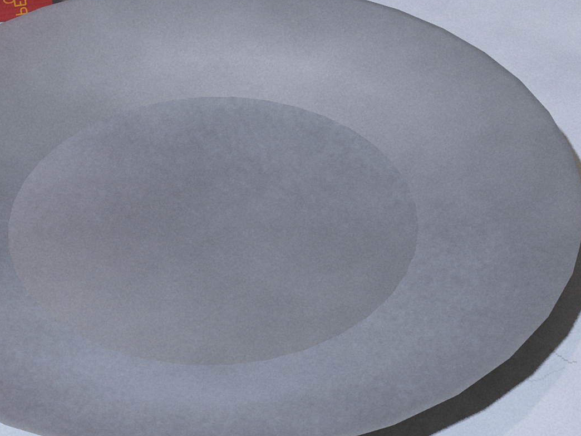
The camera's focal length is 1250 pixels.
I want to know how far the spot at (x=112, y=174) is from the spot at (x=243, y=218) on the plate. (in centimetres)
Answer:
Approximately 4.9 centimeters.
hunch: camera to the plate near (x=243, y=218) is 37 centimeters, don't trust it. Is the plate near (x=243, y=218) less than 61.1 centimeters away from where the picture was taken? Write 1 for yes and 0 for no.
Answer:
1
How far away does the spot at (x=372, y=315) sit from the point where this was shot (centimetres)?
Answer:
Approximately 37 centimeters.
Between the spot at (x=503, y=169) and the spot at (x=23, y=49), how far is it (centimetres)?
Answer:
Approximately 17.5 centimeters.
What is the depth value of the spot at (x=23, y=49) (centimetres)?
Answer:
Approximately 44.8 centimeters.
